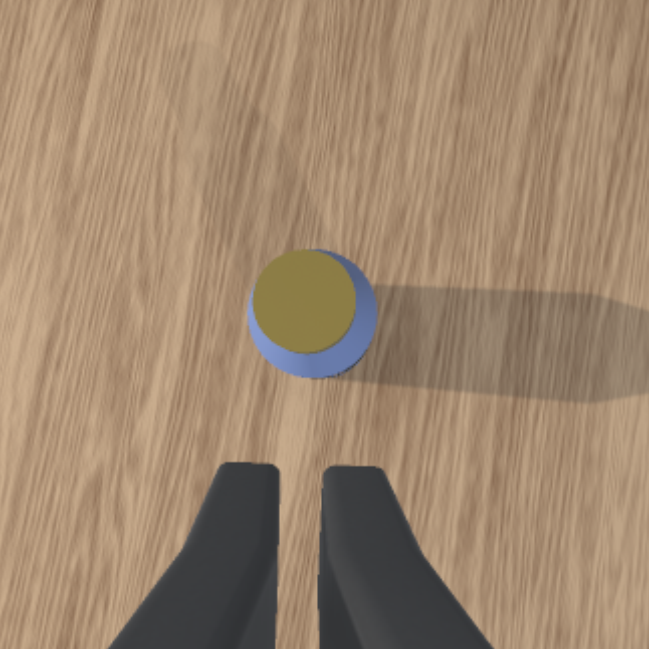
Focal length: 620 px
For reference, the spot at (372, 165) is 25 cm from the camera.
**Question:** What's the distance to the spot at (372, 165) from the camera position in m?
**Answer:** 0.25

